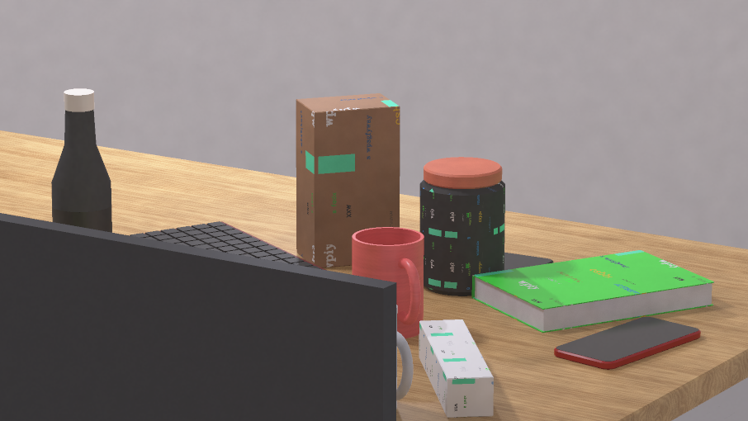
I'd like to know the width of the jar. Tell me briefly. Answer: I'd put it at 9 cm.
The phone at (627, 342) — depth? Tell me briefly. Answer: It's roughly 328 cm from the lens.
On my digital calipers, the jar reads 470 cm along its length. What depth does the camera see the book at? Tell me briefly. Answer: It's roughly 339 cm from the lens.
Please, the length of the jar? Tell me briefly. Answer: 470 cm can't be right. It looks like about 14 cm.
